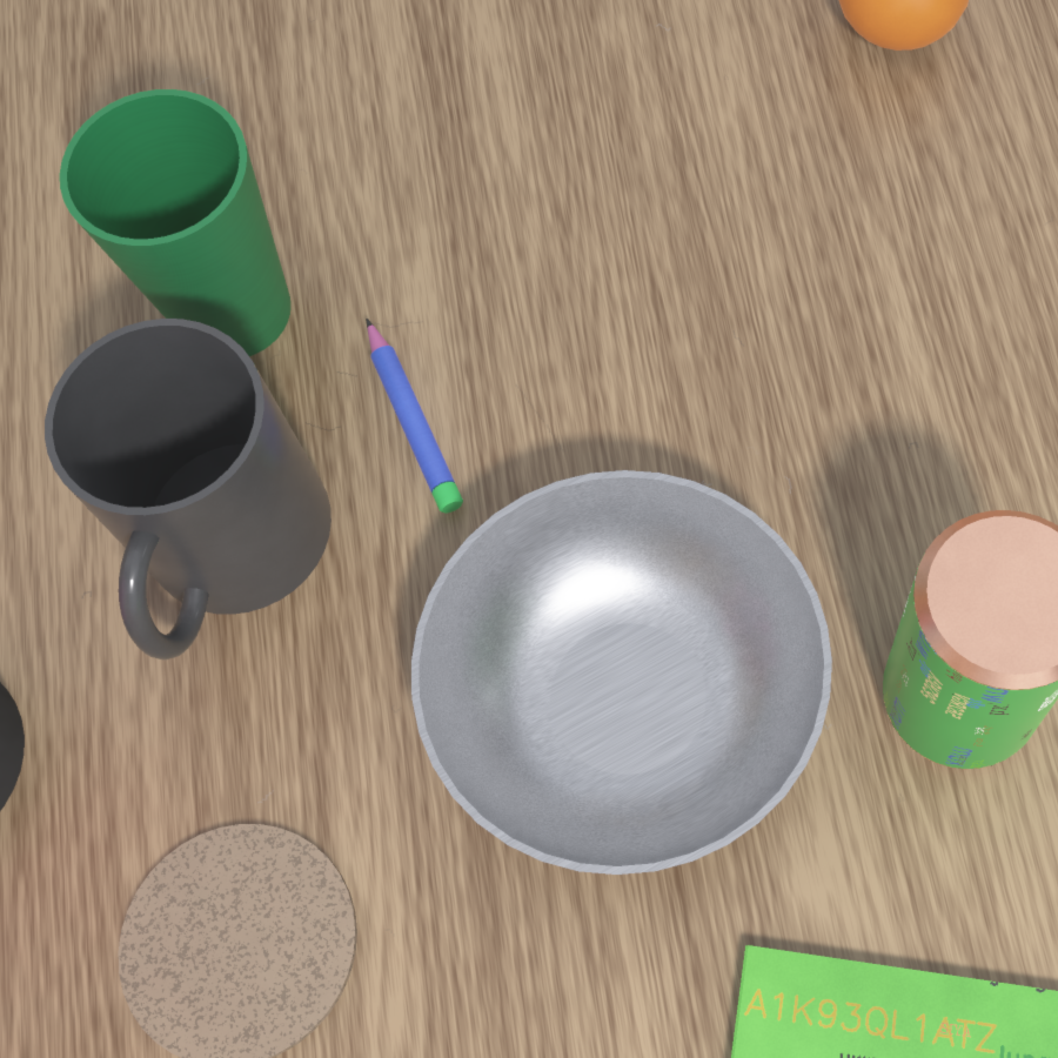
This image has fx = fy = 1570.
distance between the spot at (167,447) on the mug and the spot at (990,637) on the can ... 0.363 meters
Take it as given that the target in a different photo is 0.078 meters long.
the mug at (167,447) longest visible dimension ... 0.13 meters
